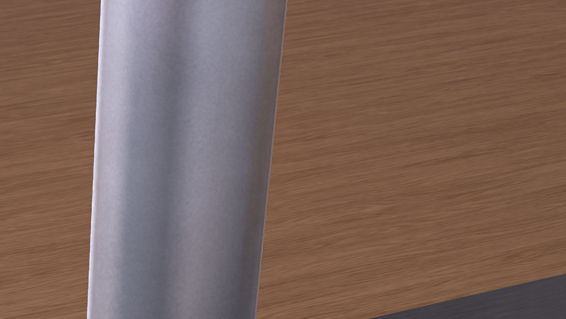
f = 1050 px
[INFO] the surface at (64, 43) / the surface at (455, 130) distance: 131 centimetres.
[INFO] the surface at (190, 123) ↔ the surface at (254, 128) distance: 2 centimetres.
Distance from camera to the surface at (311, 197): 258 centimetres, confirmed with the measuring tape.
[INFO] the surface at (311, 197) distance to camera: 258 centimetres.
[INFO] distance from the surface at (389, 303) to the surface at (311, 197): 48 centimetres.
